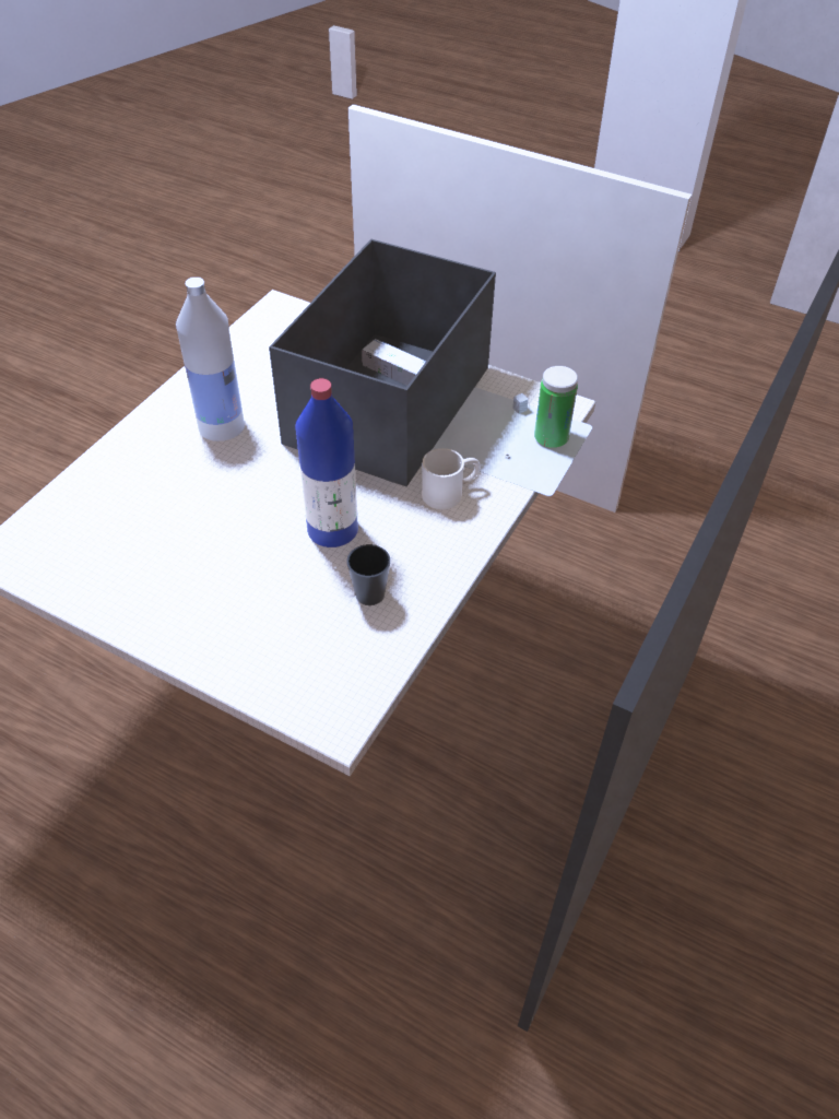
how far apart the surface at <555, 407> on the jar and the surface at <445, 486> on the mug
approx. 0.26 m

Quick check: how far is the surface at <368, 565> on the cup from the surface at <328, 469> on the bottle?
approx. 0.17 m

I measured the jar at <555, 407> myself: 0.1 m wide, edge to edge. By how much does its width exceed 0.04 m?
0.06 m

